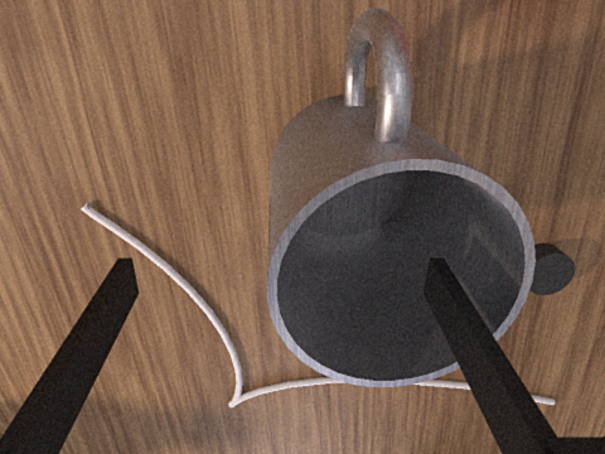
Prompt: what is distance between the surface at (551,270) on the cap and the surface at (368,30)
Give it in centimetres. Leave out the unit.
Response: 19.4

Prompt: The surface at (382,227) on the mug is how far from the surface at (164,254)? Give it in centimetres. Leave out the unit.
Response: 12.7

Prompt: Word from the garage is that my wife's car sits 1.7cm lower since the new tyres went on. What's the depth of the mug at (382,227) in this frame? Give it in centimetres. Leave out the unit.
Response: 23.6

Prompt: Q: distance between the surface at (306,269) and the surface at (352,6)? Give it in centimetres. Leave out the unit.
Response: 12.3

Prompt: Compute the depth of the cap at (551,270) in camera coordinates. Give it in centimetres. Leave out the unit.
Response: 25

